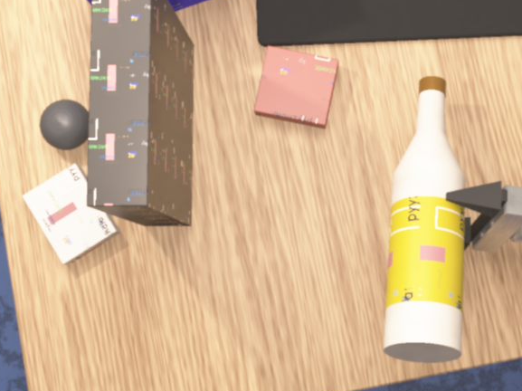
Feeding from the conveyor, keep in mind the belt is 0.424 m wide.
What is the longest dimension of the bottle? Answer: 0.306 m
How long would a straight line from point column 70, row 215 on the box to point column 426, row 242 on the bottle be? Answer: 0.401 m
